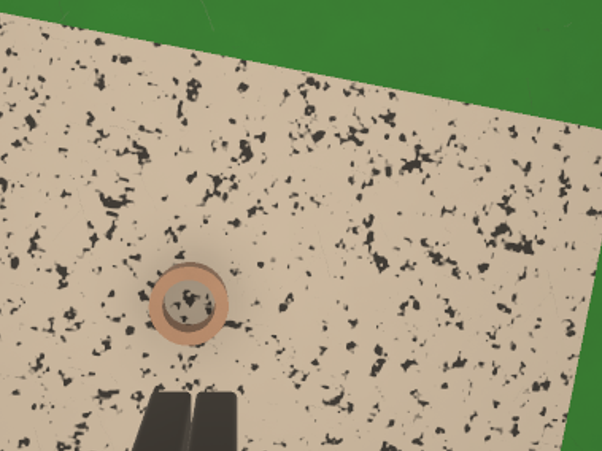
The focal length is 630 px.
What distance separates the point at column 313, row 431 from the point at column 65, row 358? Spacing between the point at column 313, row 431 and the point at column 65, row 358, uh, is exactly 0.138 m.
Based on your figure, 0.138 m.
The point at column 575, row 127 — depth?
It's 0.356 m away.
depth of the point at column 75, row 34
The camera is 0.313 m from the point at column 75, row 34.
